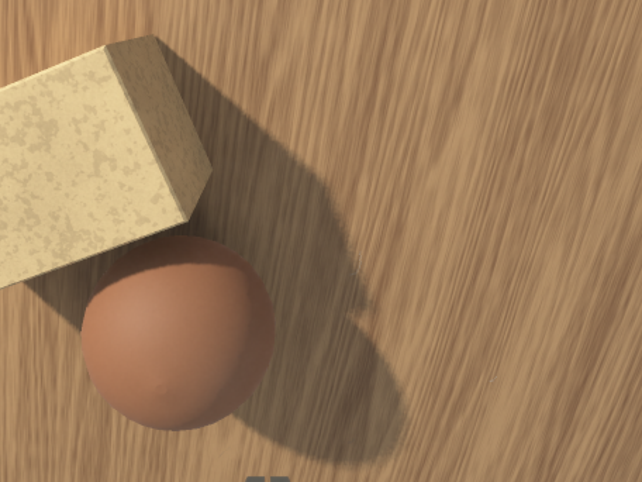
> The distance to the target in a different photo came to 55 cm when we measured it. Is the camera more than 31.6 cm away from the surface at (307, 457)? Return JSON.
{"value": false}
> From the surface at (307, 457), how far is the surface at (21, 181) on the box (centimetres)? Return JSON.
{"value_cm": 17.9}
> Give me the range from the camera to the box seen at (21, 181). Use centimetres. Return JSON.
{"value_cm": 15.8}
